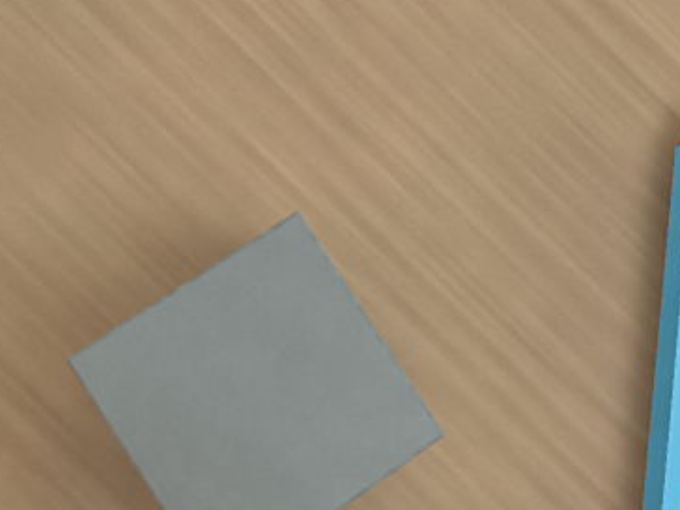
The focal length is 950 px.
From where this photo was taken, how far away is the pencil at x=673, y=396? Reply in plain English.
Depth: 6.9 inches.
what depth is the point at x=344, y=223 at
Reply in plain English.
Roughly 7 inches from the viewpoint.
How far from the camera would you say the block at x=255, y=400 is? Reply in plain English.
Close to 5.3 inches.
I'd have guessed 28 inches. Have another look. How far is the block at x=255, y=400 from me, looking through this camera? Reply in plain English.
Maybe 5.3 inches.
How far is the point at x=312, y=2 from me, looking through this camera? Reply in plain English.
About 7.1 inches from the camera.
